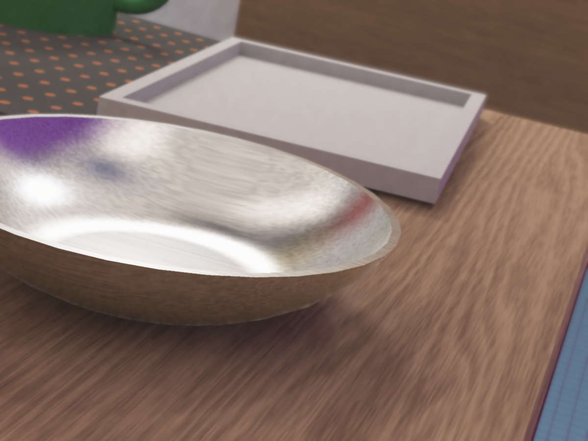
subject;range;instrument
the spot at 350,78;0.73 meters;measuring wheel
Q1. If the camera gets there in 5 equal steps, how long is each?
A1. 0.146 meters

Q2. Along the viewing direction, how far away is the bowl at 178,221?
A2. 0.438 meters

